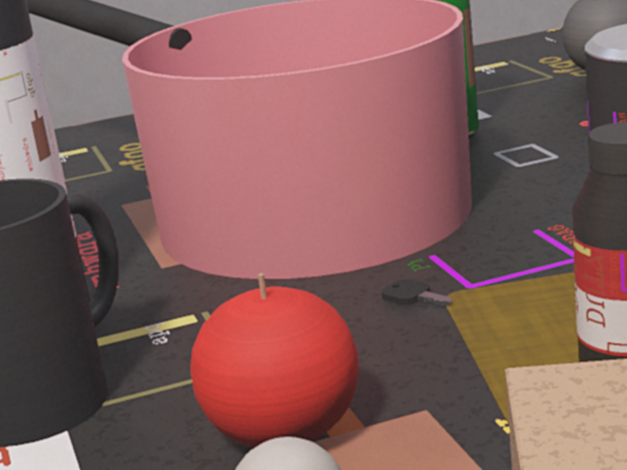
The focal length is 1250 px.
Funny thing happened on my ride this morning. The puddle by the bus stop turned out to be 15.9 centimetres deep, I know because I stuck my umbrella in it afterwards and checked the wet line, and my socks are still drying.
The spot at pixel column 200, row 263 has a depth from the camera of 71.5 centimetres.
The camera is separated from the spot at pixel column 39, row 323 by 53.8 centimetres.
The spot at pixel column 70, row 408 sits 55.7 centimetres from the camera.
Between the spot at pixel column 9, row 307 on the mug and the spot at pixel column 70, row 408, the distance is 5.8 centimetres.
